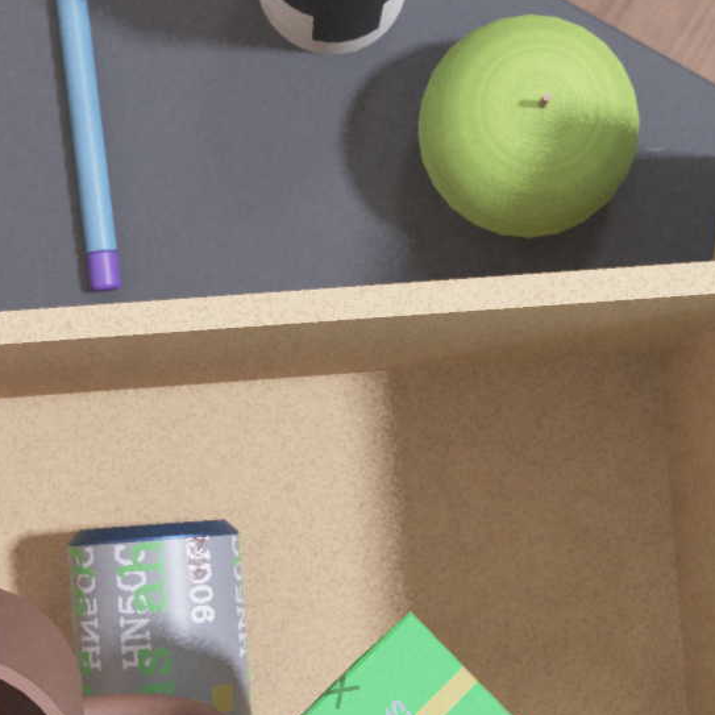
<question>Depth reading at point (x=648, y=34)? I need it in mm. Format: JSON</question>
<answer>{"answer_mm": 1235}</answer>
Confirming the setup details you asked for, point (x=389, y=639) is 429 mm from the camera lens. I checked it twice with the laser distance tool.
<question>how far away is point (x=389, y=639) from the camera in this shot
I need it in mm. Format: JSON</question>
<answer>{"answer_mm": 429}</answer>
